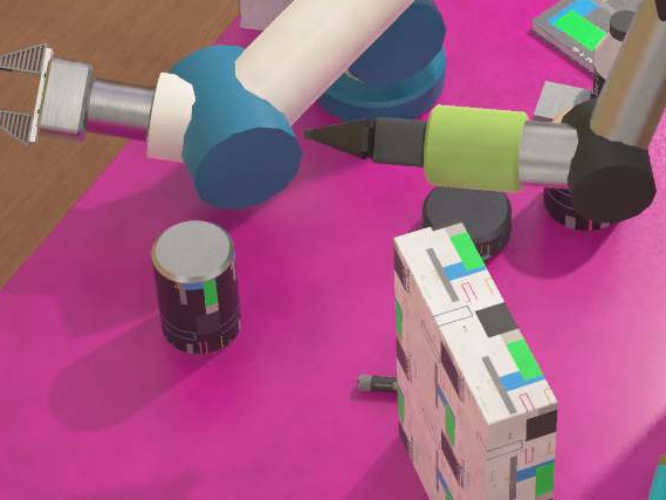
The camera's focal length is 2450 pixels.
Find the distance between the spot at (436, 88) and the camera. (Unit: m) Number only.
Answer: 2.43
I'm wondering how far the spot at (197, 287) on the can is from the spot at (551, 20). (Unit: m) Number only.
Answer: 0.54
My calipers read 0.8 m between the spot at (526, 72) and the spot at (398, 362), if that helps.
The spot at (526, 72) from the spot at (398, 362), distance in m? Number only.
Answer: 0.8
